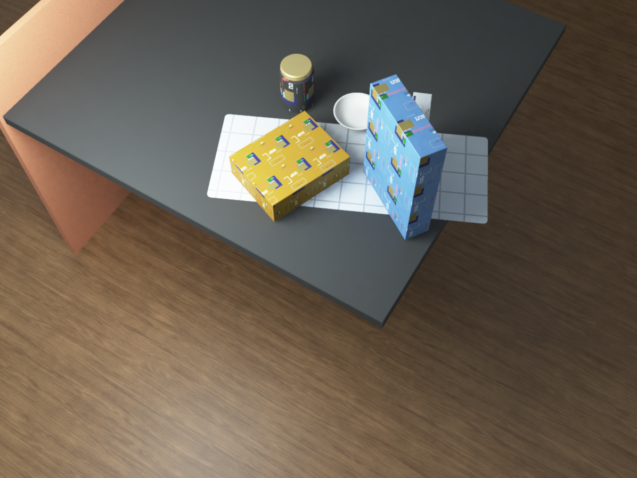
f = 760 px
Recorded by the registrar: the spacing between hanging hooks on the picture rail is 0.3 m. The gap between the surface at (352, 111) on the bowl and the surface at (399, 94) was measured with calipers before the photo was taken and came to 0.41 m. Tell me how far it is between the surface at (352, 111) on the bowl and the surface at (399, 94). The answer is 0.41 m.
